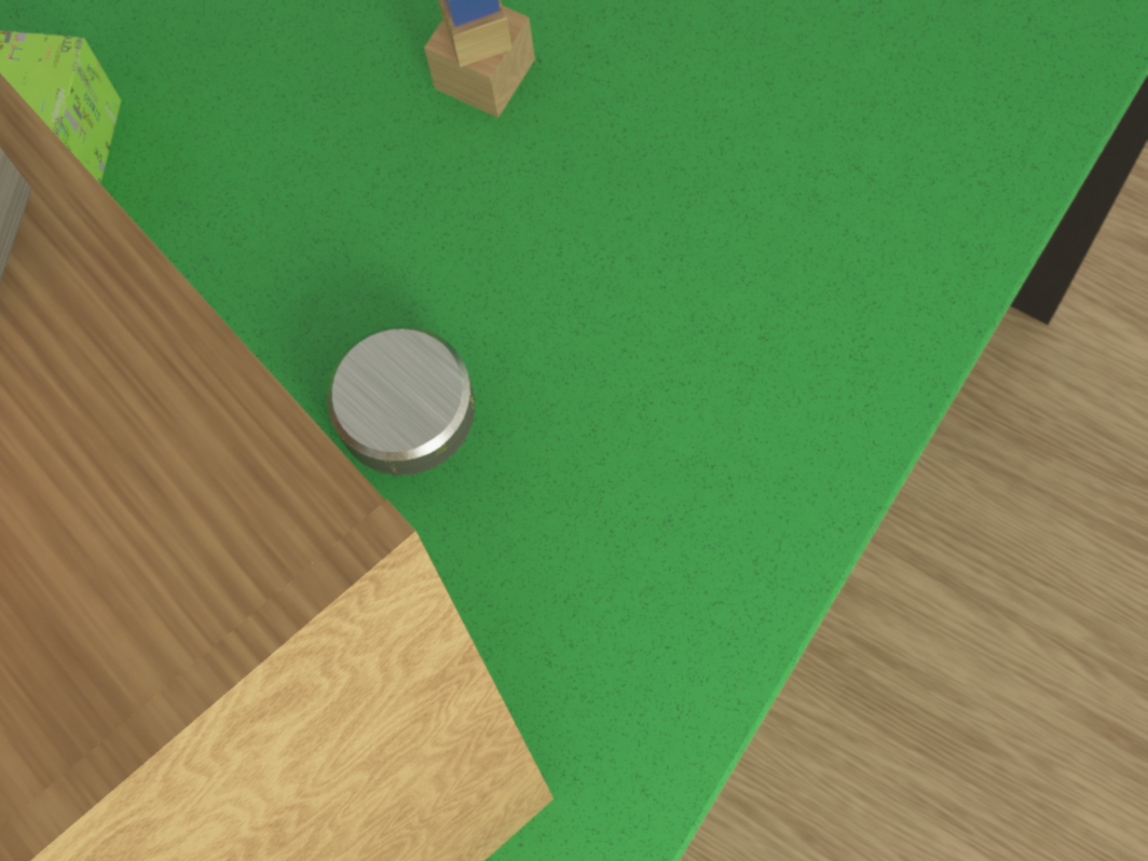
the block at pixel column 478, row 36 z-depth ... 999 mm
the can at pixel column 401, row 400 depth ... 972 mm
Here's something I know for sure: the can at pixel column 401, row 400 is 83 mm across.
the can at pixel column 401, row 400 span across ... 83 mm
